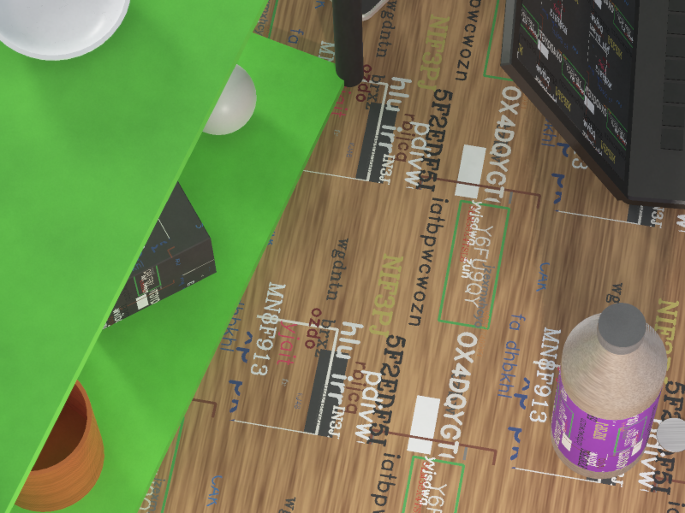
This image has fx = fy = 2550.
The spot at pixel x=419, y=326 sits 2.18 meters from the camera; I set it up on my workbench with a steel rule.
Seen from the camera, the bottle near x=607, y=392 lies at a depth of 1.96 meters.
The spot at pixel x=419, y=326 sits 2.18 meters from the camera.
